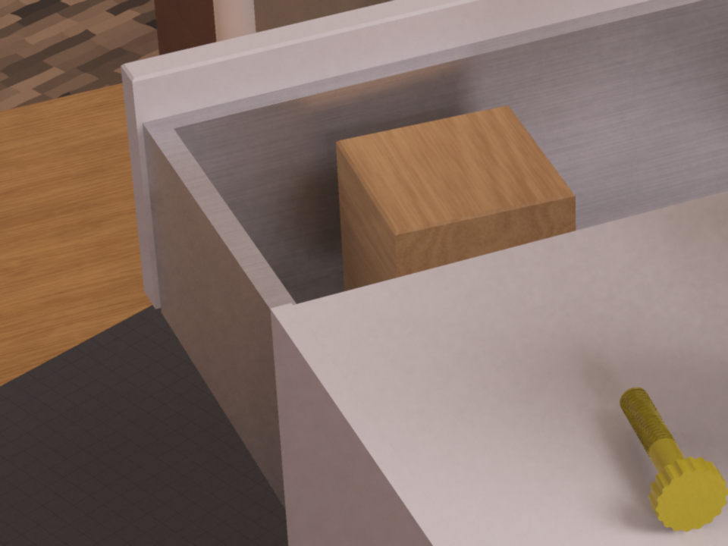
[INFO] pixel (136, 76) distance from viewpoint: 39in
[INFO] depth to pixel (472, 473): 31in
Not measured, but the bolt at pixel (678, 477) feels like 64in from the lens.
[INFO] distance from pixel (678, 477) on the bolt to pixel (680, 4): 13in
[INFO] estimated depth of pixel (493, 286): 34in
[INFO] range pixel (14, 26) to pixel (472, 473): 96in
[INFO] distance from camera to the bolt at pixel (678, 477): 30in
